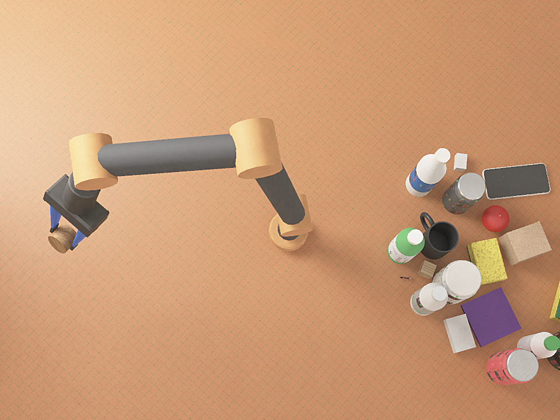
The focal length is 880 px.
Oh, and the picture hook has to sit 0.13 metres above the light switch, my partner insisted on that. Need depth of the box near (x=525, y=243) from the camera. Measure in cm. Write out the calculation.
Real size ≈ 9.5 cm
Endpoints: (504, 251), (545, 236)
Size in the image = √((545 − 504)² + (251 − 236)²) = 44 px
Depth = focal length × real size / size in the image = 880 × 9.5 / 44 = 190.0 cm
